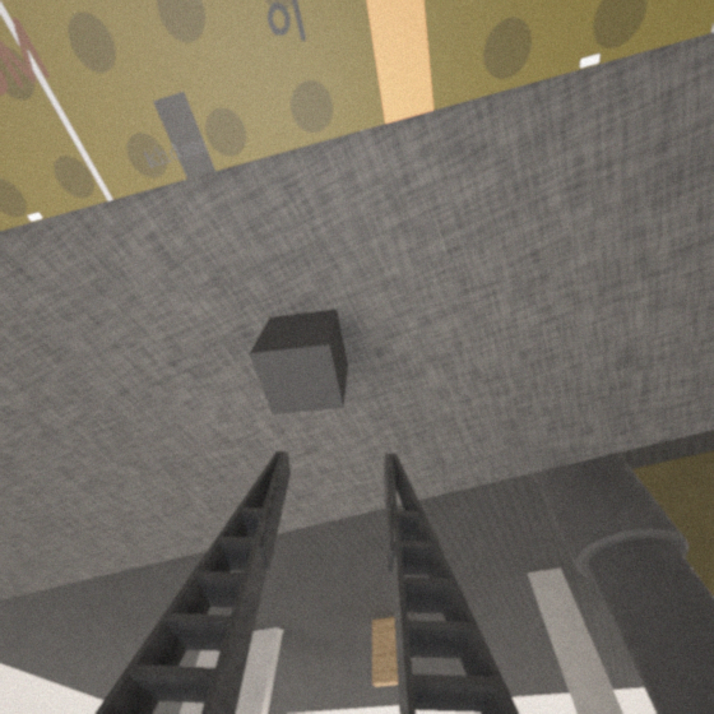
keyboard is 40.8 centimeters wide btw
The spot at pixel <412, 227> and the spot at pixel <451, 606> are 15.8 centimeters apart.
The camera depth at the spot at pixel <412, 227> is 17.5 centimeters.
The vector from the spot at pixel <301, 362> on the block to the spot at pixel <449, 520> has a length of 166.2 centimeters.
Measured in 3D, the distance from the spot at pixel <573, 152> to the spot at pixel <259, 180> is 14.7 centimeters.
